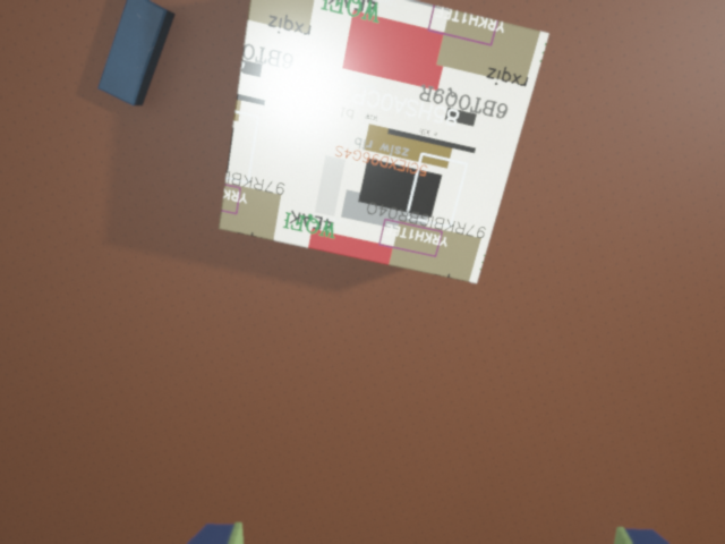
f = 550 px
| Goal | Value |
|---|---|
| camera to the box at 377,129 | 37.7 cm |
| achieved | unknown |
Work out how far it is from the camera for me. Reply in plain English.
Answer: That's 29.1 cm.
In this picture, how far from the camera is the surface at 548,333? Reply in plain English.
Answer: Close to 40.2 cm.
